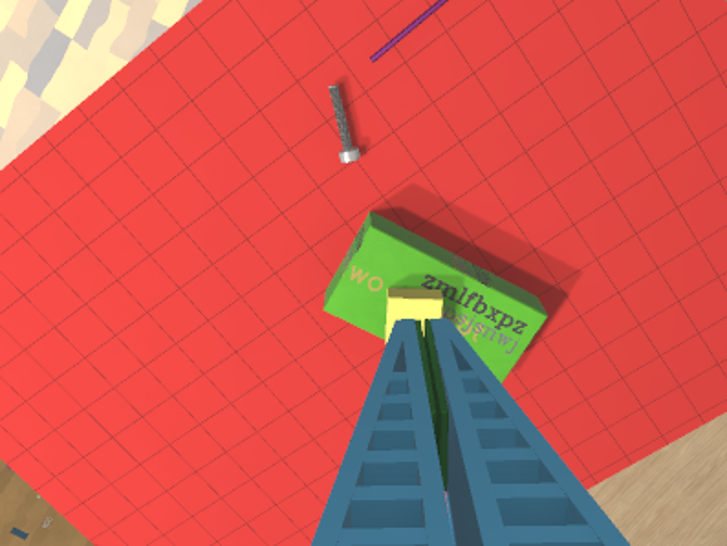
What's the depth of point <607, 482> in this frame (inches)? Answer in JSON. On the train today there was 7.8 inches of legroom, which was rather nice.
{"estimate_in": 64.7}
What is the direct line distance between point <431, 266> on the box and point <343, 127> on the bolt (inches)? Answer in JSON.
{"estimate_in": 3.6}
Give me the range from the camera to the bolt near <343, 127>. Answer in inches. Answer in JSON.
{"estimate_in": 16.2}
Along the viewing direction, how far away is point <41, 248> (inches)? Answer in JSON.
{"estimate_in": 17.5}
